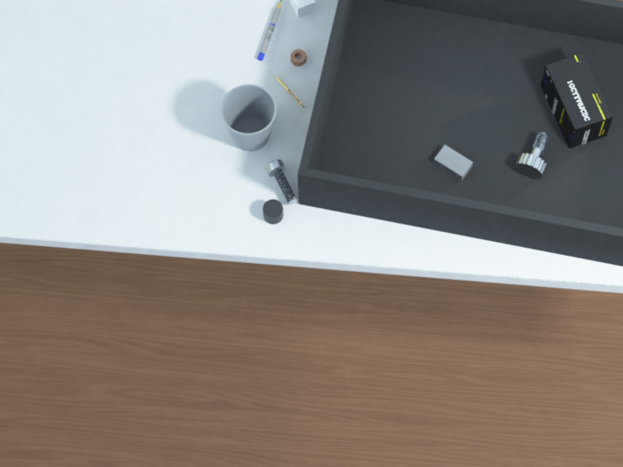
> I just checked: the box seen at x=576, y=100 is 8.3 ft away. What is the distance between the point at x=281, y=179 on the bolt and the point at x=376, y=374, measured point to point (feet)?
2.5 ft
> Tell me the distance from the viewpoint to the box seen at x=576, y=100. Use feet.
8.3 ft
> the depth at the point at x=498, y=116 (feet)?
8.5 ft
